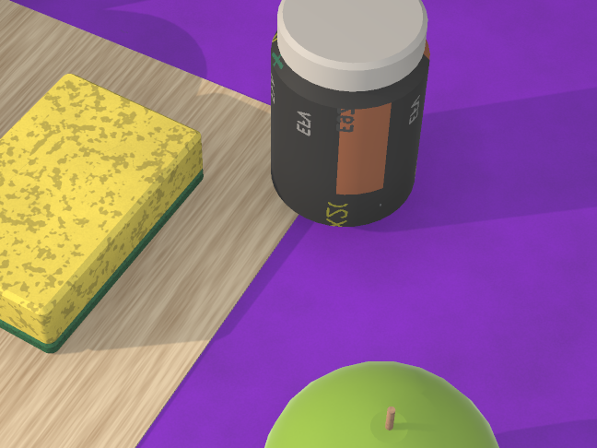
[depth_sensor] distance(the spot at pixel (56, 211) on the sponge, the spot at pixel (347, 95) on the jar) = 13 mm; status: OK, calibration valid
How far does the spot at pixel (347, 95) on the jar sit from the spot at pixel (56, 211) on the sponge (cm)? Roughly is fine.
It looks closer to 13 cm, so I'd double-check that 13 mm.

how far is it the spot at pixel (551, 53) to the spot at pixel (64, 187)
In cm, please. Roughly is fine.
~24 cm.

